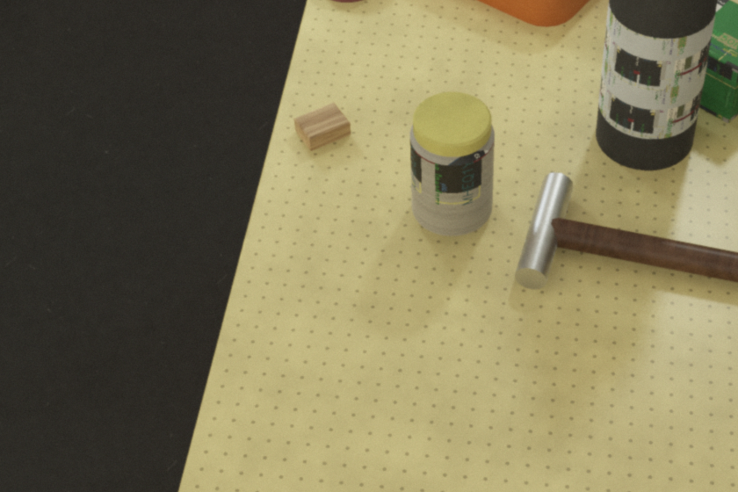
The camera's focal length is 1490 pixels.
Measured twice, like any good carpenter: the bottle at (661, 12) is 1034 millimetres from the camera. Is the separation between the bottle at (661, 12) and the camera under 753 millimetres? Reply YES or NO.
NO
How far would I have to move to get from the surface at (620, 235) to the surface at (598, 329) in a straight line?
Roughly 74 millimetres
